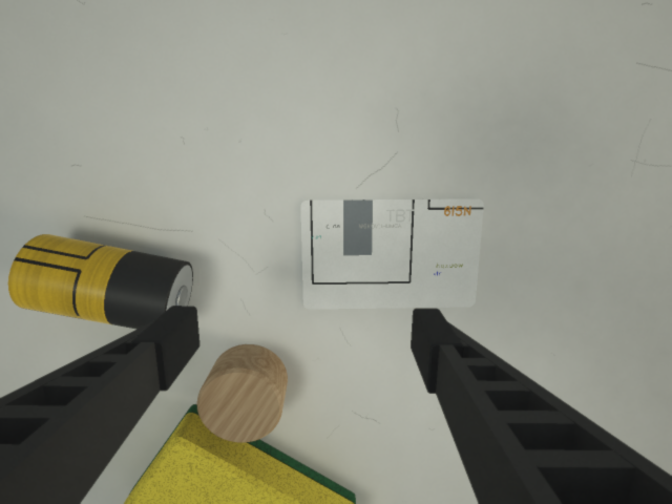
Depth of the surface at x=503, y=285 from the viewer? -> 188 mm
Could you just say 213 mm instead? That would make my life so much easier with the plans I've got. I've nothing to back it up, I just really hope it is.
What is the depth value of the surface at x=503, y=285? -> 188 mm
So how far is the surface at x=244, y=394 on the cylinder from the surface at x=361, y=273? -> 77 mm
